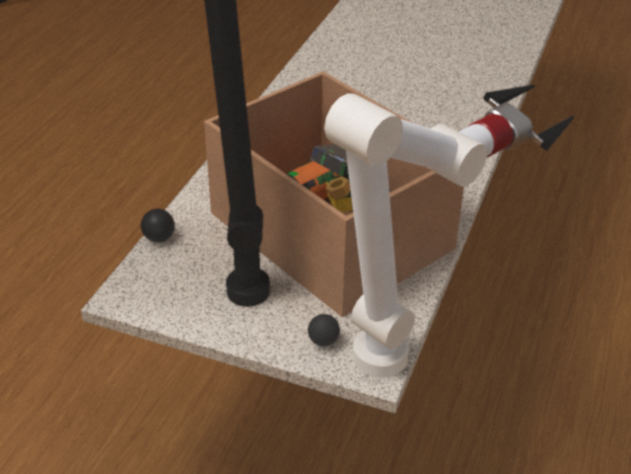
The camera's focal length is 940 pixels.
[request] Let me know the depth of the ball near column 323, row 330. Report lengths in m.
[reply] approximately 1.6 meters
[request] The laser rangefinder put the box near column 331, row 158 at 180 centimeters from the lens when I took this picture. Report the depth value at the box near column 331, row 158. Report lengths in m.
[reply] 1.8 meters
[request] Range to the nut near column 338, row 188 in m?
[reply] approximately 1.72 meters
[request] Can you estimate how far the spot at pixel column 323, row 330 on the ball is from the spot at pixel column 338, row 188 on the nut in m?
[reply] approximately 0.27 meters
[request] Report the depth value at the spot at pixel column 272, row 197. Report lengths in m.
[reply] approximately 1.73 meters
